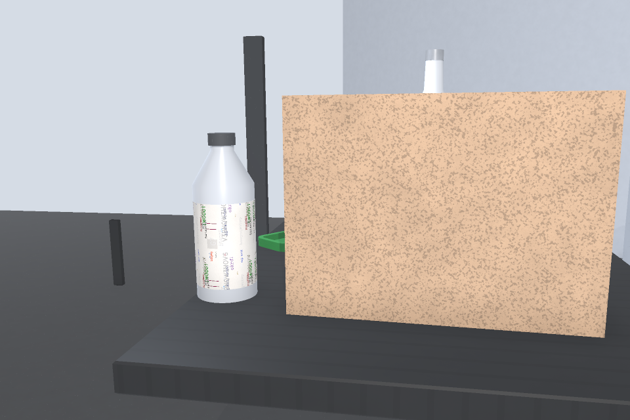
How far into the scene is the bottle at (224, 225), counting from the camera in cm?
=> approx. 59.3 centimeters
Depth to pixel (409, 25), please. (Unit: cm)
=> approx. 533.7 centimeters
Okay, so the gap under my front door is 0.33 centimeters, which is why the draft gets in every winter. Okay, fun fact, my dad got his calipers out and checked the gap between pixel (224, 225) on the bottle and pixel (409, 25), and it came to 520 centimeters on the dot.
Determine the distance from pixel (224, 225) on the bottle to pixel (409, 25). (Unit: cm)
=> 520 centimeters
